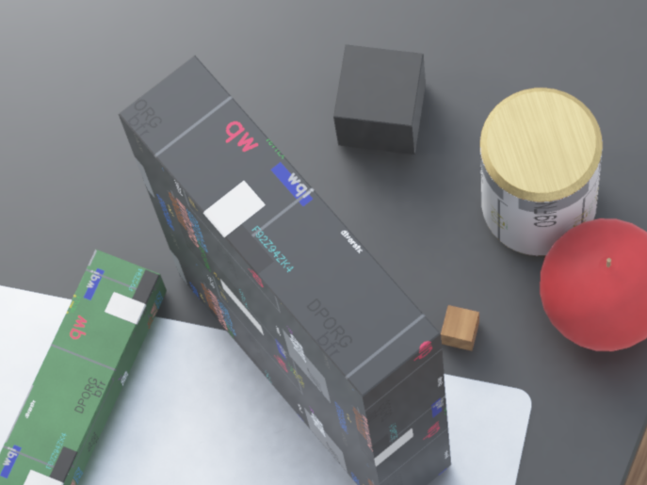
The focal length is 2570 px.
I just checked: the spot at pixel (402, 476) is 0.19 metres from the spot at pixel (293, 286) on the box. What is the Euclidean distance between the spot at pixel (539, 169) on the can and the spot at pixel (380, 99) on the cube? 0.11 metres
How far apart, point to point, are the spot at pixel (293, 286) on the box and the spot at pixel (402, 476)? Straight line: 0.19 metres.
